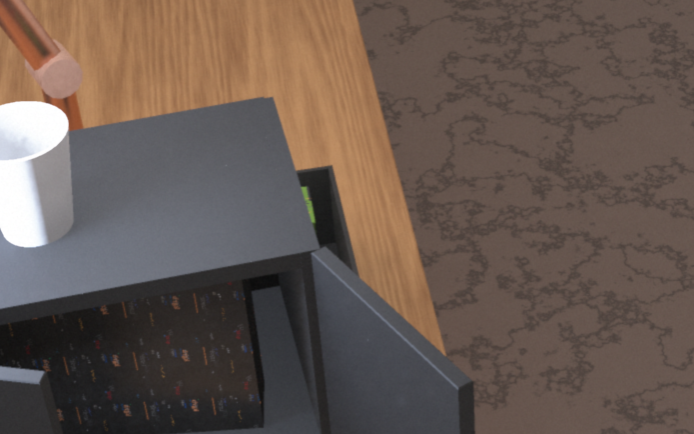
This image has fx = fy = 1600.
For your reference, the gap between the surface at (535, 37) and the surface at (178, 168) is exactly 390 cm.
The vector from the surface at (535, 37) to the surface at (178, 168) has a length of 390 cm.
